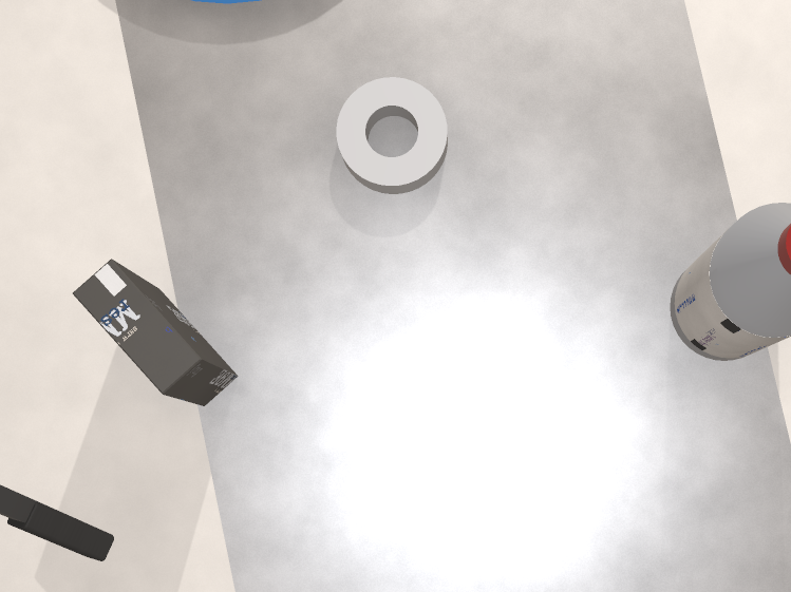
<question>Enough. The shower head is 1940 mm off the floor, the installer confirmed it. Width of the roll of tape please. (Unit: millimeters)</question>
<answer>66</answer>
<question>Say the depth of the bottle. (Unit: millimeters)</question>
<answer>520</answer>
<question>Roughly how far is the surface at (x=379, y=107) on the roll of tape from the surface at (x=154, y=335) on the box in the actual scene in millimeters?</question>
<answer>200</answer>
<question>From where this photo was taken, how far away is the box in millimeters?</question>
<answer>574</answer>
